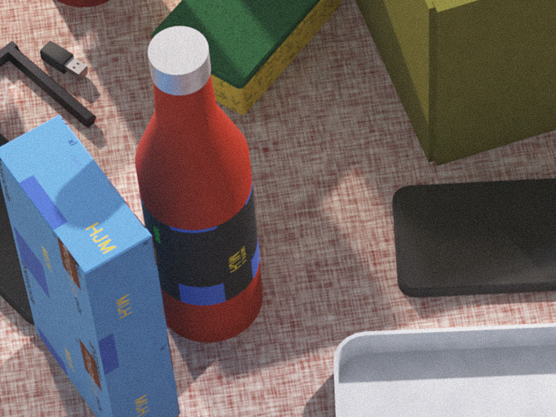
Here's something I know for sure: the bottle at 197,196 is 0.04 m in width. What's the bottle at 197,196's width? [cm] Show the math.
True size: about 4.0 cm (from the question)
Answer: 4.0 cm
